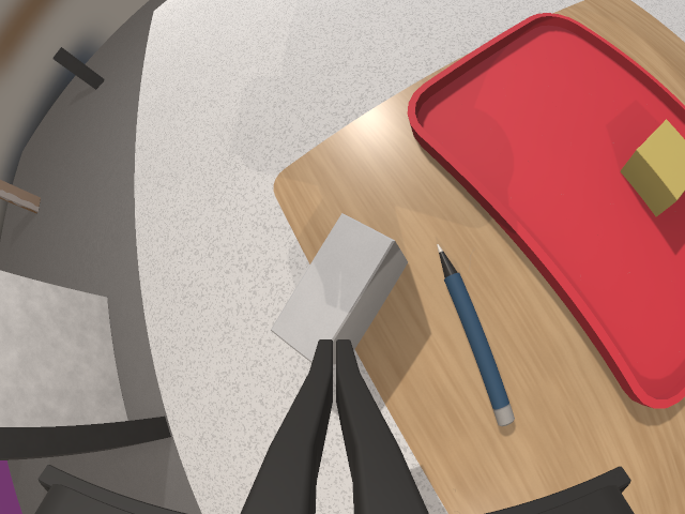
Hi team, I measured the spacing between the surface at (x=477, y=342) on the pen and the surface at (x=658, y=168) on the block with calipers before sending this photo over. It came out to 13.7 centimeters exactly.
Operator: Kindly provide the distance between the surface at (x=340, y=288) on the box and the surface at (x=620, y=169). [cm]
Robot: 17.6 centimeters
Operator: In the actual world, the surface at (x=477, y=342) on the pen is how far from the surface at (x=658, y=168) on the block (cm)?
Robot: 13.7 centimeters
